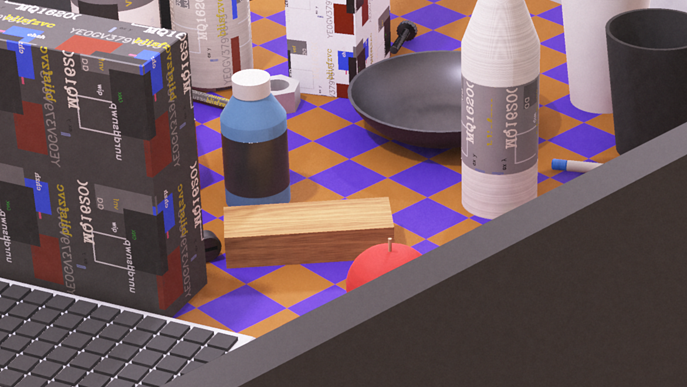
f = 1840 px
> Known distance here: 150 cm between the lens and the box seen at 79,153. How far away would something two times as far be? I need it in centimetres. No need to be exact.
Going by the figure you gave, it's 300 cm.
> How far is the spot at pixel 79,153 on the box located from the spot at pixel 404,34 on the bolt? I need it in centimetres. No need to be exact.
I get 60 cm.
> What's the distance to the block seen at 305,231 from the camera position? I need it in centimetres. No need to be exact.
That's 161 cm.
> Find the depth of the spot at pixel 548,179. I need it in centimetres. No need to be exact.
Depth: 174 cm.
